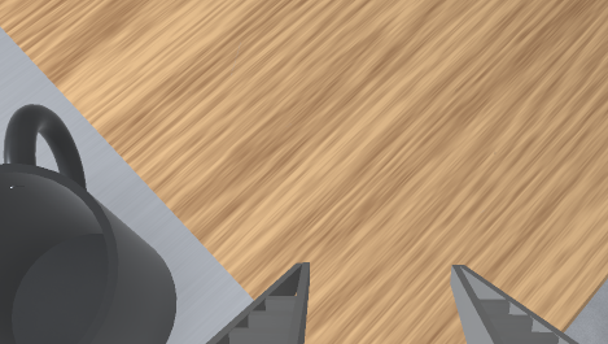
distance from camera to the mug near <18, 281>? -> 10.5 inches.
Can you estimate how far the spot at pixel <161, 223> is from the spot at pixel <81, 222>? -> 1.5 inches.
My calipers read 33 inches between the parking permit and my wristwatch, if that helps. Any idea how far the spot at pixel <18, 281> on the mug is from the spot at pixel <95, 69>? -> 4.3 inches.
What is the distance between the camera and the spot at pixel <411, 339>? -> 10.4 inches.
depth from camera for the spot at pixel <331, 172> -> 11.5 inches.
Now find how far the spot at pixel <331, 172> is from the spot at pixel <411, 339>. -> 3.5 inches.
